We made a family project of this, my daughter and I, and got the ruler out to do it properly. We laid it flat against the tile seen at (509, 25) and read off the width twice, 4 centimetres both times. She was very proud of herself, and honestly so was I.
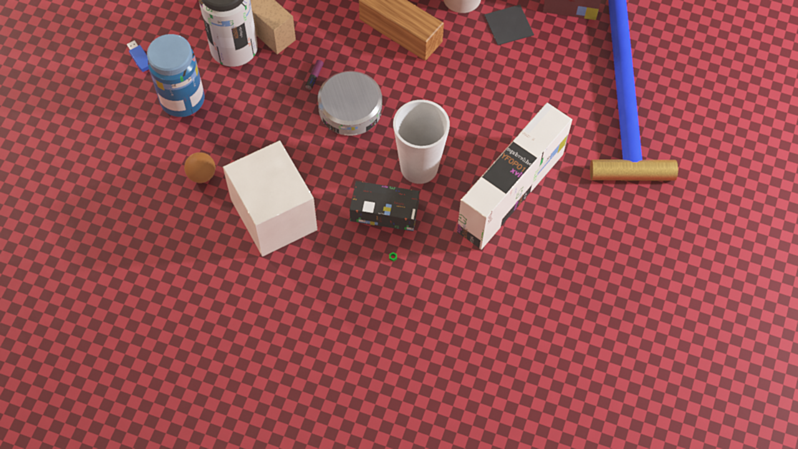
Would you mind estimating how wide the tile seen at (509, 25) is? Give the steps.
Real size = 4.0 cm (given)
So the width is 4.0 cm.
